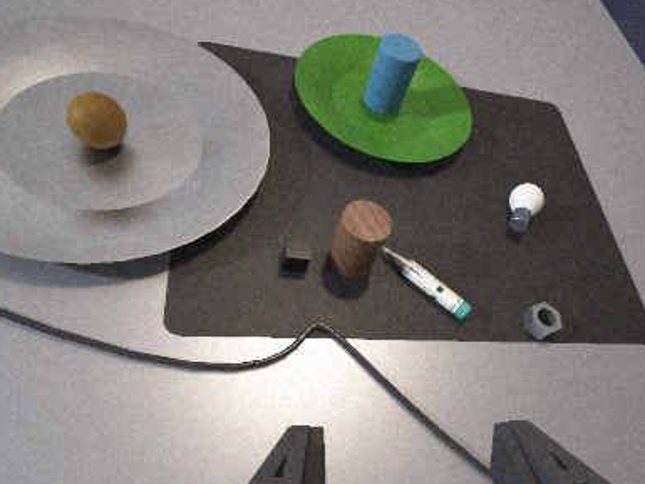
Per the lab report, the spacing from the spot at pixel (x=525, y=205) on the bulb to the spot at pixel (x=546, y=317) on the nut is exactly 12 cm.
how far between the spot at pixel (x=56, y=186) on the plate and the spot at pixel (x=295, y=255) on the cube 20.1 cm
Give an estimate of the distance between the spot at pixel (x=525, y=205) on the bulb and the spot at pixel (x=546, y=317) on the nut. 12 cm
